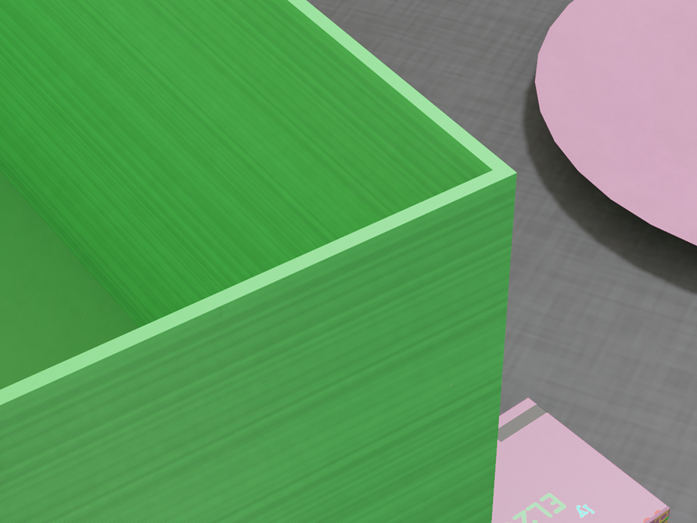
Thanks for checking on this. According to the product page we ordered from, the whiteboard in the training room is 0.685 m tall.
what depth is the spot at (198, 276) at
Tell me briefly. 0.666 m from the camera.
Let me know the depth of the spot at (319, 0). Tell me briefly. 0.926 m from the camera.
